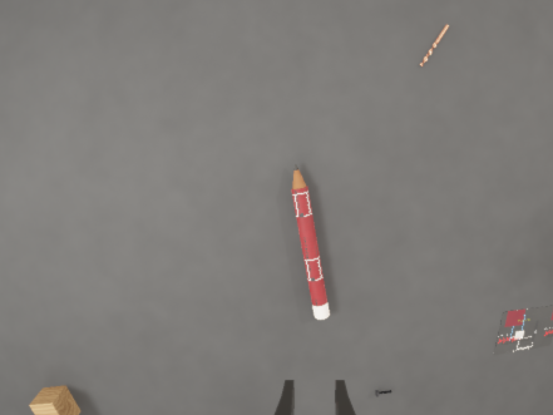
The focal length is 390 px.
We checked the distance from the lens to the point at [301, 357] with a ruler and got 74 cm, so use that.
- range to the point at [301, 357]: 74 cm.
